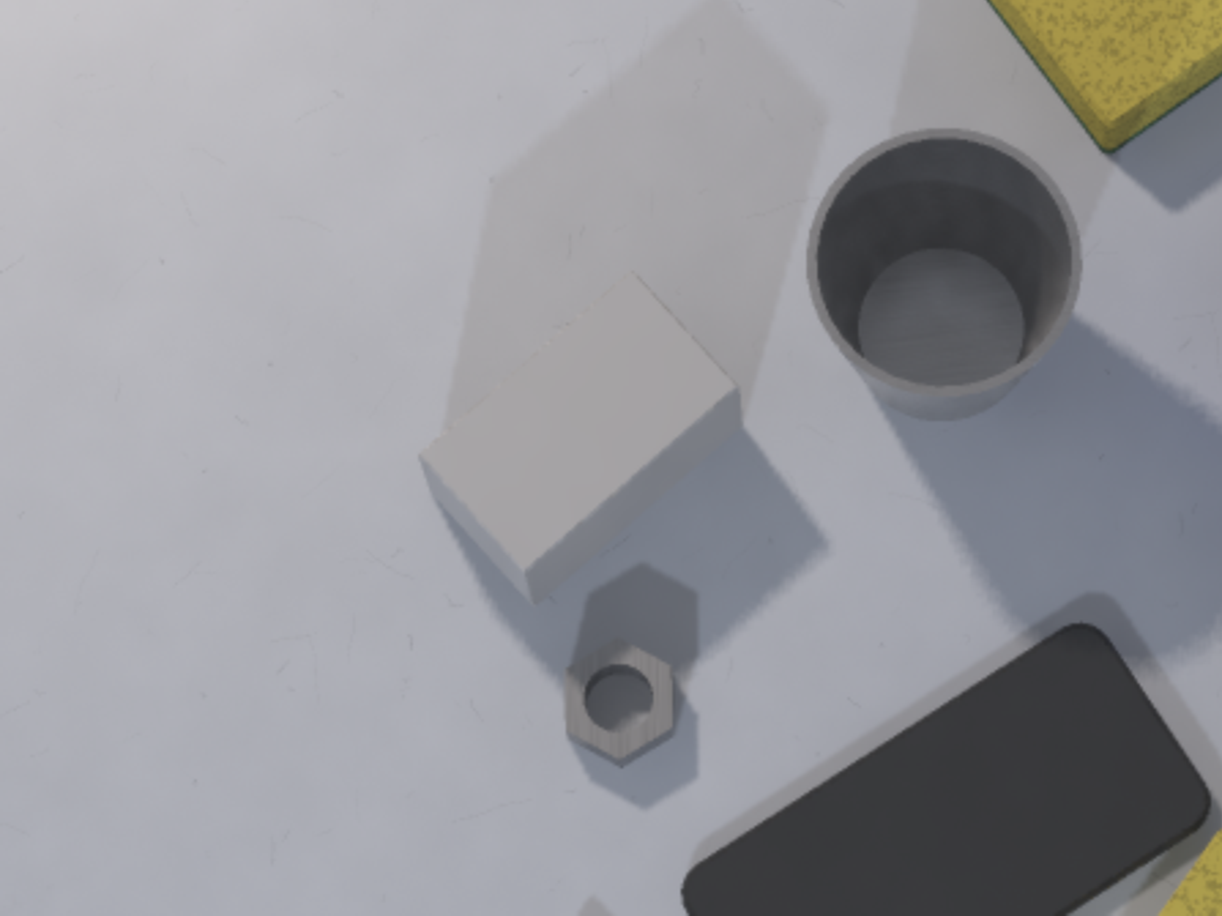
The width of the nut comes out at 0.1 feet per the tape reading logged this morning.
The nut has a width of 0.1 feet.
